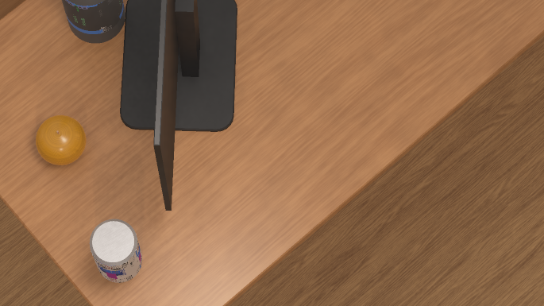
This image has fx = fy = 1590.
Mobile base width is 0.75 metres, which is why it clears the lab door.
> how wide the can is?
For the can, the width is 0.06 metres.
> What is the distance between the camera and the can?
The can has a depth from the camera of 2.19 metres.
